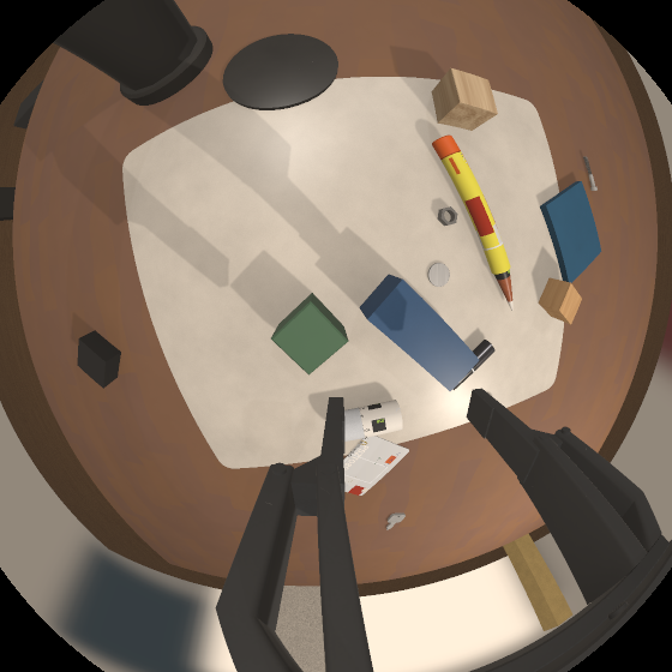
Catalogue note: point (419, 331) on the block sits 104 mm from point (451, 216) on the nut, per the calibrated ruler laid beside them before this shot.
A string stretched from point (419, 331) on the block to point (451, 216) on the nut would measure 104 mm.
